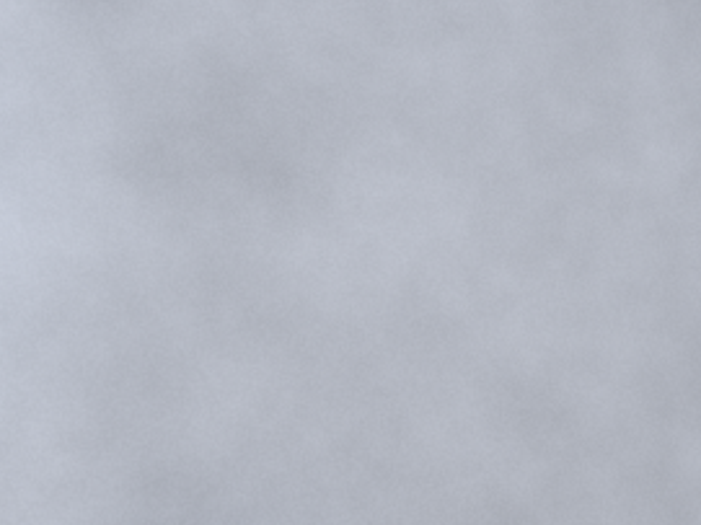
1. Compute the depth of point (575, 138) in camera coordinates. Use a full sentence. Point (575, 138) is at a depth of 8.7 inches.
Relative to the camera, point (575, 138) sits at a depth of 8.7 inches.
